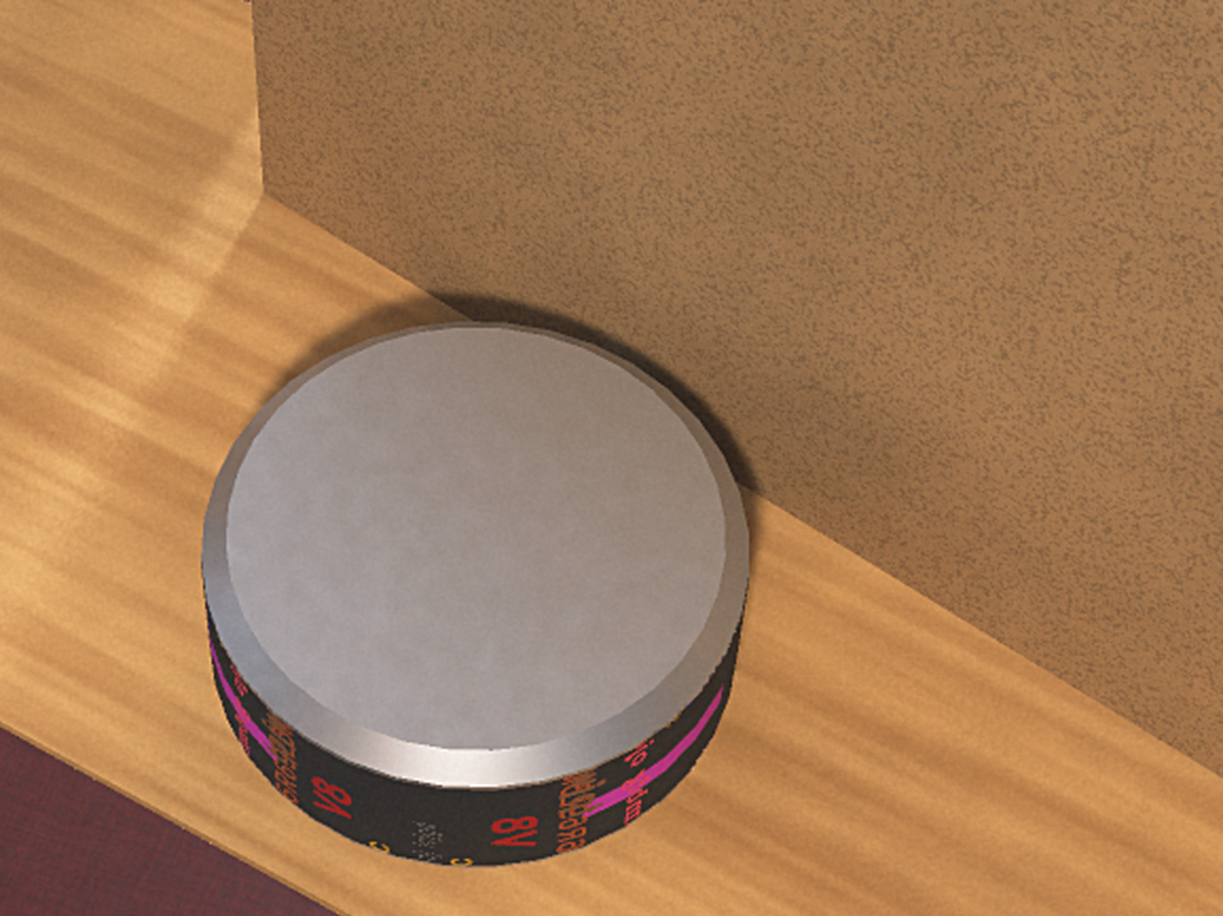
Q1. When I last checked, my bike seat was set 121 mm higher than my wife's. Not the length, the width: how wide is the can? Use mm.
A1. 83

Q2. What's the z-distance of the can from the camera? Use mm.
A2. 541

